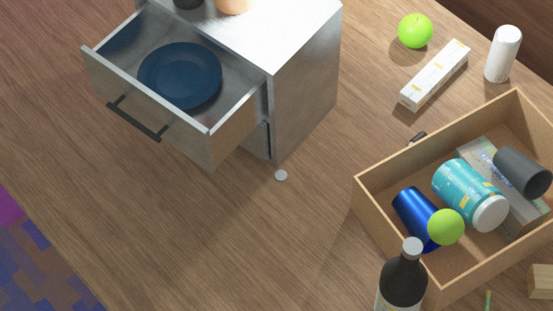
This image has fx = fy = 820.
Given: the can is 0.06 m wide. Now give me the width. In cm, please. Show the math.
Actual size ≈ 6.0 cm (from the question)
So the width is 6.0 cm.
